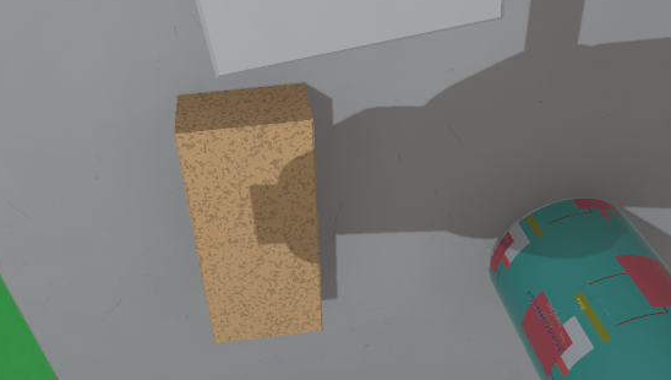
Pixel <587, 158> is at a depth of 0.286 m.
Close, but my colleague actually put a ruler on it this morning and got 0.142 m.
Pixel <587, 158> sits 0.142 m from the camera.
